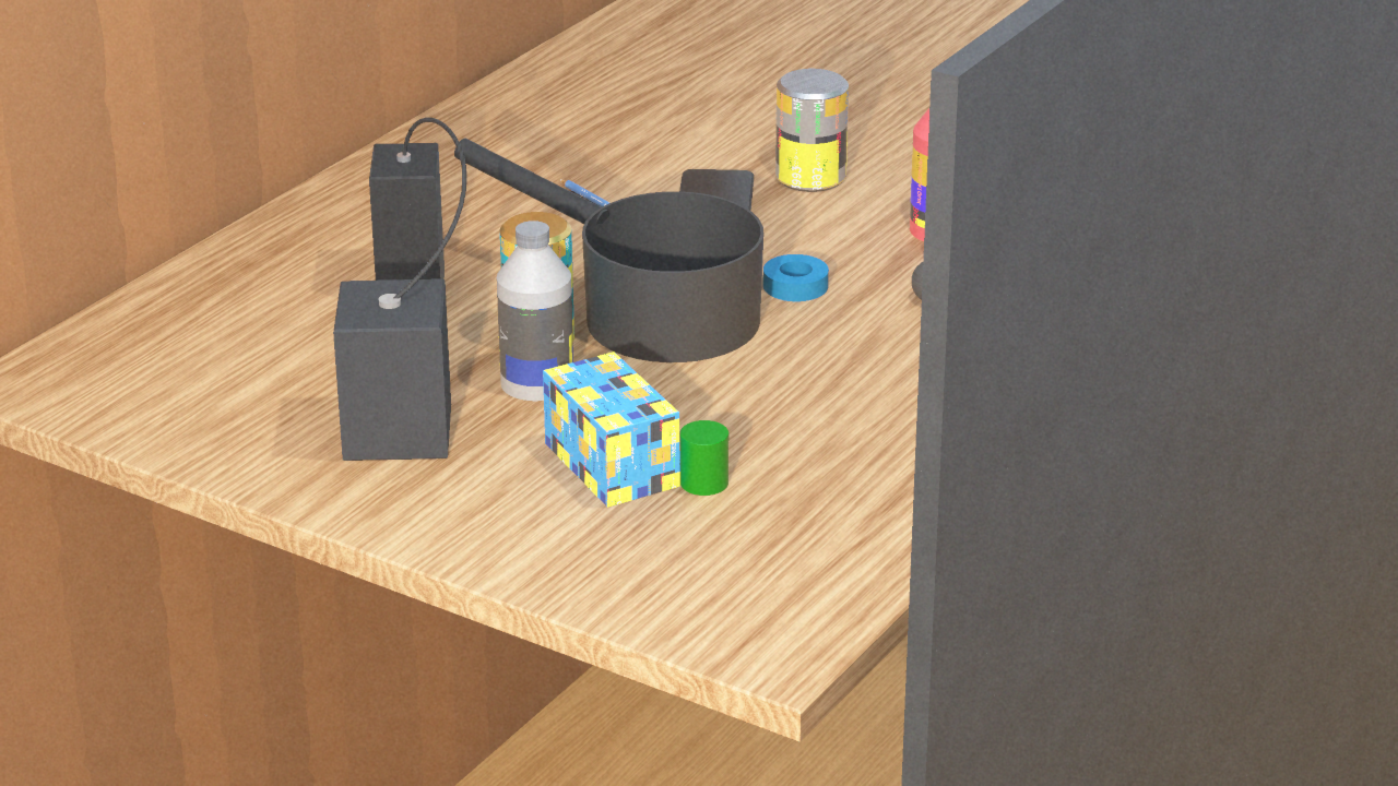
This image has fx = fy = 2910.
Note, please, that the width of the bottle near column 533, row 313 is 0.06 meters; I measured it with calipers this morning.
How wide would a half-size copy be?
0.03 meters.
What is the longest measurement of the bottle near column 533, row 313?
~0.15 meters.
